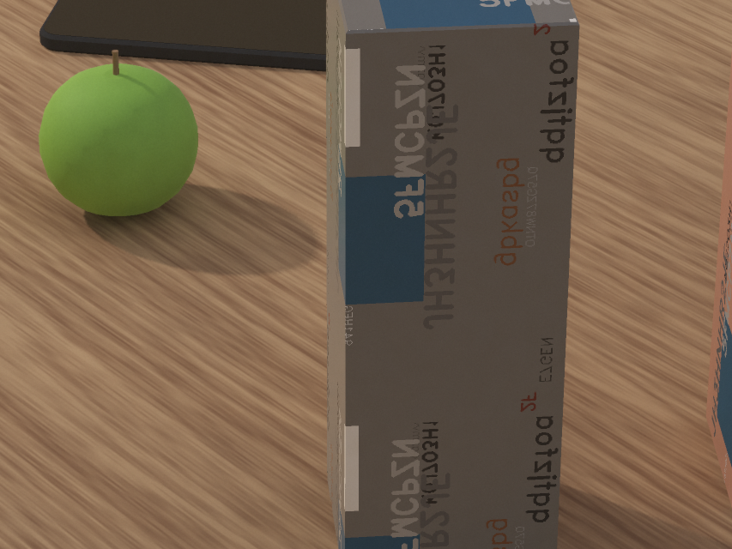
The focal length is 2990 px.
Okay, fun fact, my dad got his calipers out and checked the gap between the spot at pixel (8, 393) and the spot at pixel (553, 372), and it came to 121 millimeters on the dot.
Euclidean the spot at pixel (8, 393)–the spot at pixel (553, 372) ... 121 millimeters
